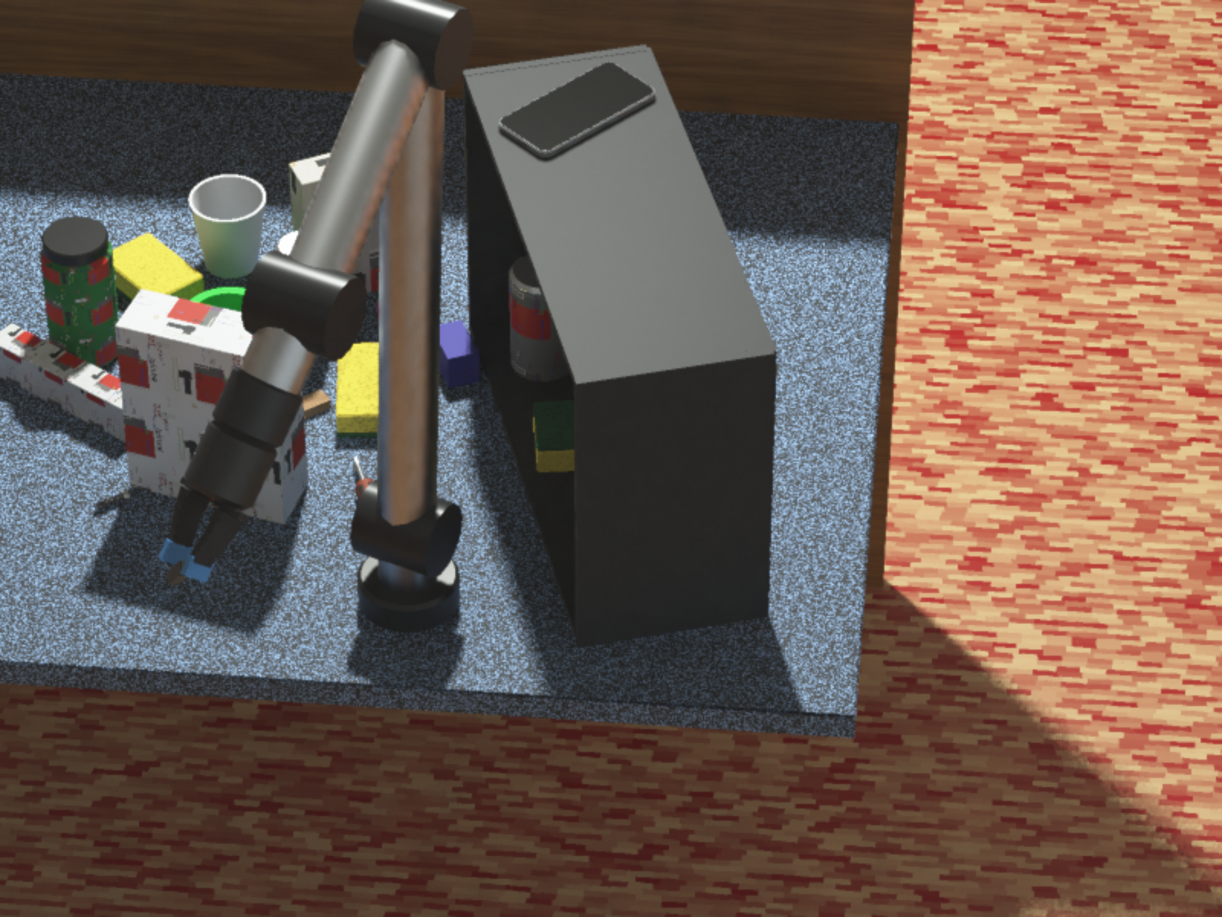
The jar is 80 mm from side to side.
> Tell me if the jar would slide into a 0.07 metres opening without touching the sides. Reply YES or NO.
NO
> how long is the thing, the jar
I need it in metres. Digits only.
0.17
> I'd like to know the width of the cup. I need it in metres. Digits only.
0.08
